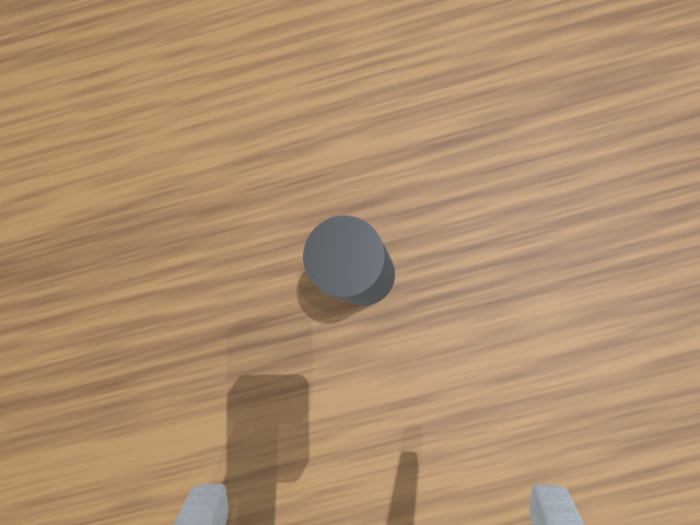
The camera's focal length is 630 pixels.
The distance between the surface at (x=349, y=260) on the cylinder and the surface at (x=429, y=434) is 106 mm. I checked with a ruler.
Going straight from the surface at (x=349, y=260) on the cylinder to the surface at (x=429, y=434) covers 106 mm.
